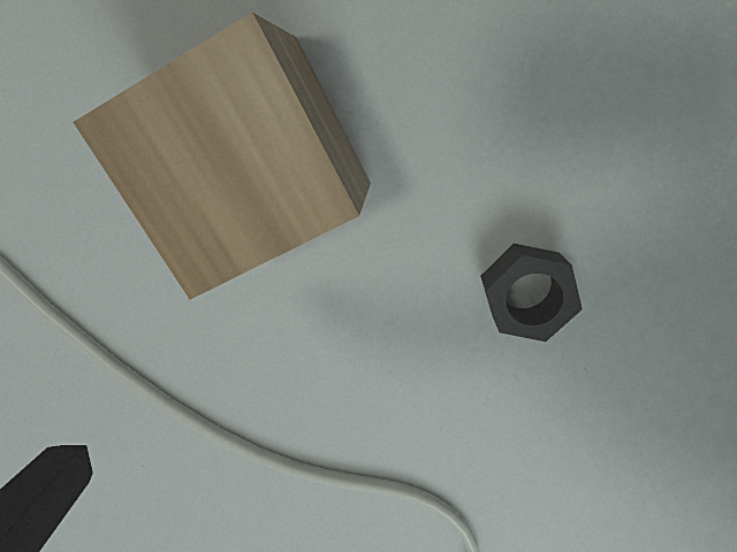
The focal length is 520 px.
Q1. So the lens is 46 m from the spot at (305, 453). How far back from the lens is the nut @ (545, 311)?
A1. about 0.164 m

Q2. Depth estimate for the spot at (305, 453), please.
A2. It looks closer to 0.196 m, so I'd double-check that 46 m.

